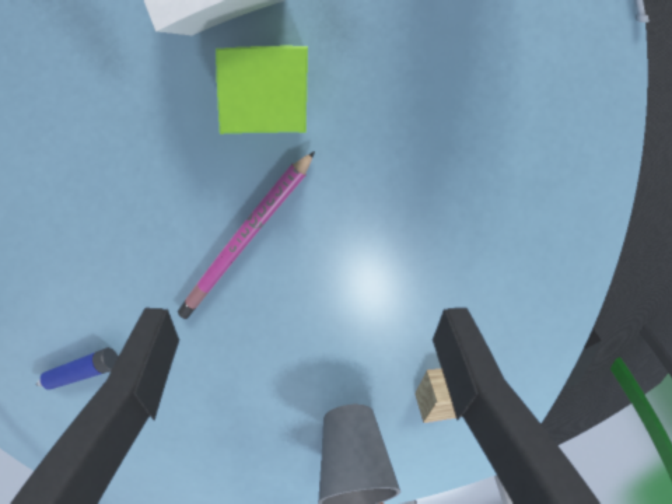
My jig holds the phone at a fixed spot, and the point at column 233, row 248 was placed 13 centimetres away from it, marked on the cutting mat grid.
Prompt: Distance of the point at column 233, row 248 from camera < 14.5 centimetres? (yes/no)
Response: yes

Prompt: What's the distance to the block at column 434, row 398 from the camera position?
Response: roughly 18.9 centimetres

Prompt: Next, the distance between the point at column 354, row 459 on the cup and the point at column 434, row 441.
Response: roughly 14.6 centimetres

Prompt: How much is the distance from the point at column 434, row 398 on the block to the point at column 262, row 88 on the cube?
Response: roughly 18.9 centimetres

